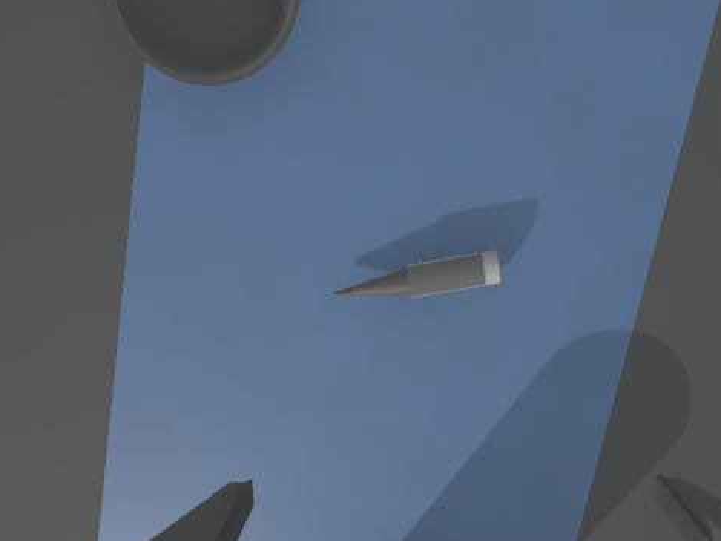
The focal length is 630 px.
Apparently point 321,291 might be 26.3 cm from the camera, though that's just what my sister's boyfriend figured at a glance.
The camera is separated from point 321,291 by 33.4 cm.
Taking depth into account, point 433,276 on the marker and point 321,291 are 6.2 cm apart.
